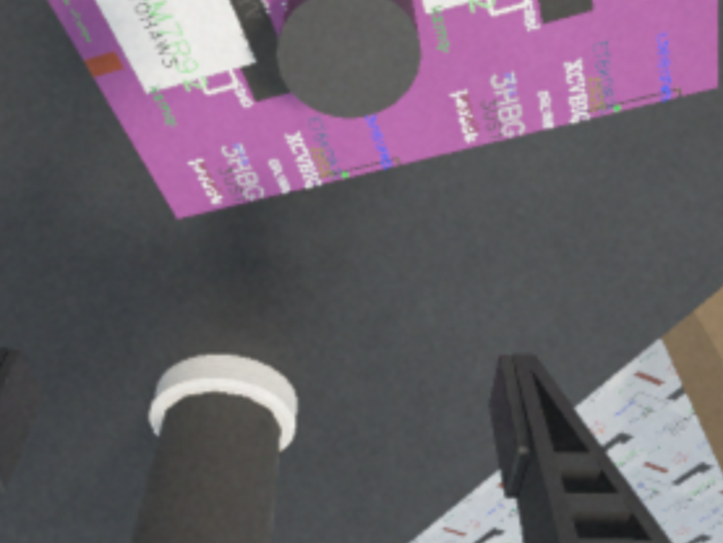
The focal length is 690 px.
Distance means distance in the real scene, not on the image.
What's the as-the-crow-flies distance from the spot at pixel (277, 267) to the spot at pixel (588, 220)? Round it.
17 centimetres.

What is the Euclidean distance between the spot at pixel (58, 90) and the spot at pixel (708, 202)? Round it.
32 centimetres.

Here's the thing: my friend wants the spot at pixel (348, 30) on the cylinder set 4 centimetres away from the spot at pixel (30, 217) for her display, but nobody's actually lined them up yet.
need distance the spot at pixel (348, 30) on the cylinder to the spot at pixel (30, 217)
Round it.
23 centimetres.

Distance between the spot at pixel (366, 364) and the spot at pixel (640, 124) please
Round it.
21 centimetres.

